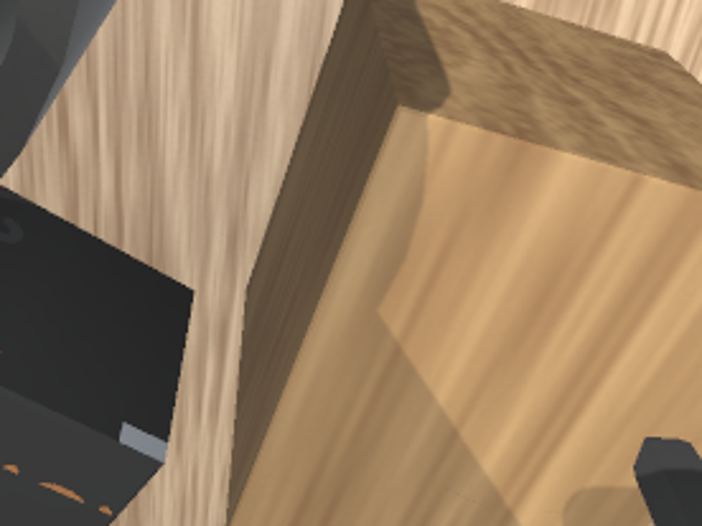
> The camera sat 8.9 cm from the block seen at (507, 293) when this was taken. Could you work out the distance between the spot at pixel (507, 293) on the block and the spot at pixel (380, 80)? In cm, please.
Measured in 3D, the distance from the spot at pixel (507, 293) on the block to the spot at pixel (380, 80) is 2.6 centimetres.
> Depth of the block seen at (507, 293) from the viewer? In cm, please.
In camera coordinates, the block seen at (507, 293) has a depth of 8.9 centimetres.
